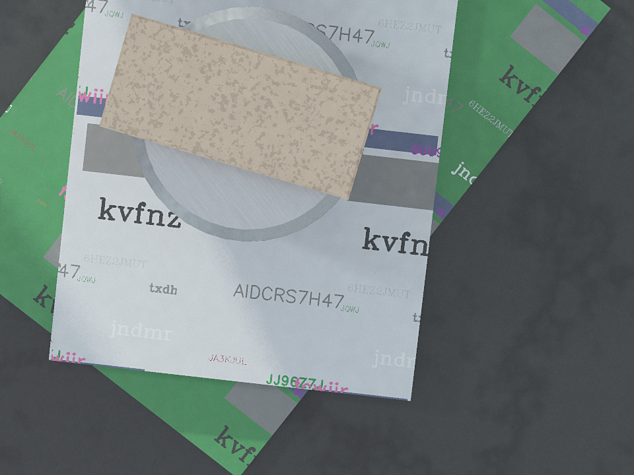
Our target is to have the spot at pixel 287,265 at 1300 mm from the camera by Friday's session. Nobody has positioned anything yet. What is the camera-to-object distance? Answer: roughly 609 mm
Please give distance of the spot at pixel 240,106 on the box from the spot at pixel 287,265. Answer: roughly 153 mm
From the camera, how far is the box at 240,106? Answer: roughly 464 mm
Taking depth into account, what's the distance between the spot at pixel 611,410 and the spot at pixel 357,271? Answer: roughly 120 mm
